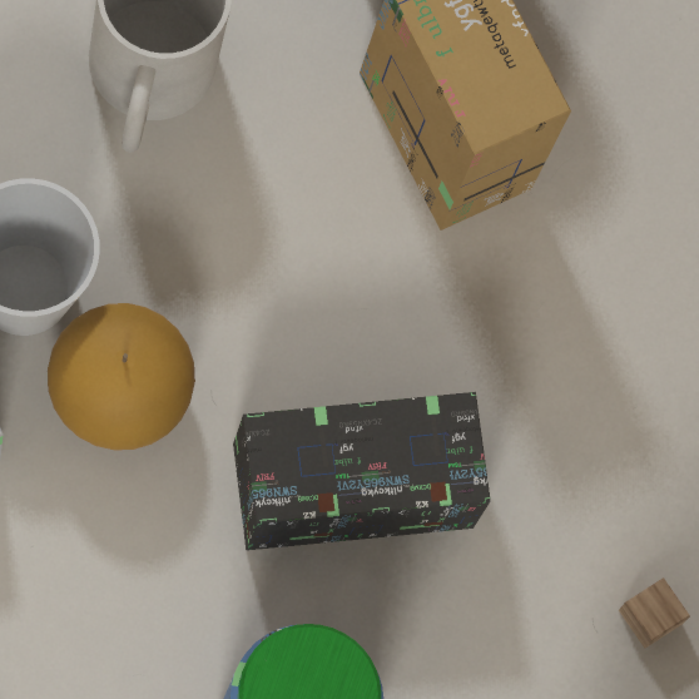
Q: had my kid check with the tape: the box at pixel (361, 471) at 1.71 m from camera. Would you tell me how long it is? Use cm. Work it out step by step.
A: Distance ≈ 171.0 cm, as given
Opposite edges: (238, 483), (483, 459)
Apparent size = √((483 - 238)² + (483 - 459)²) = 246 px
Focal length ≈ 4350 px
Actual size = distance × apparent size / focal length = 171.0 × 246 / 4350 = 9.7 cm
